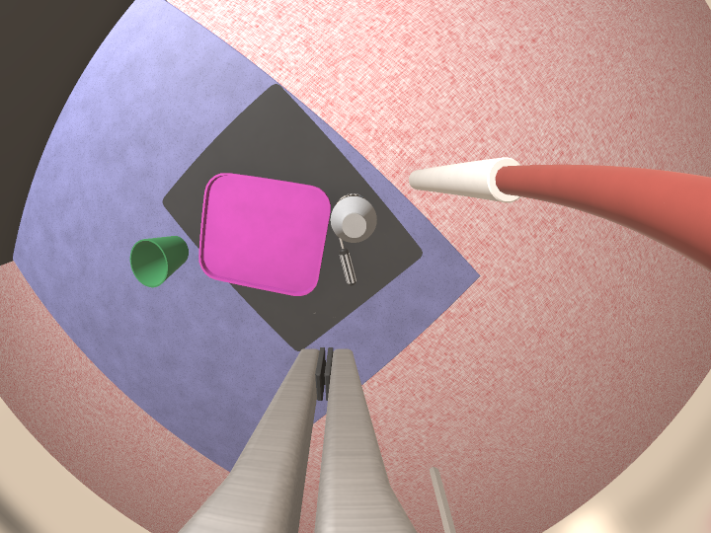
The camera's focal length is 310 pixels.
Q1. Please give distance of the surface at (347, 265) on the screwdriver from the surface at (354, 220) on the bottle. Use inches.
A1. 8.3 in

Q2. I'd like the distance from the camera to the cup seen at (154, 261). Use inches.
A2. 21.4 in

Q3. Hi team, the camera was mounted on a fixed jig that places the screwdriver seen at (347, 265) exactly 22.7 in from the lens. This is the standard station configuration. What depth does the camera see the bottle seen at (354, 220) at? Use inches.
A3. 14.7 in

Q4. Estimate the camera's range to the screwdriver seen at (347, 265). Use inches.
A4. 22.7 in

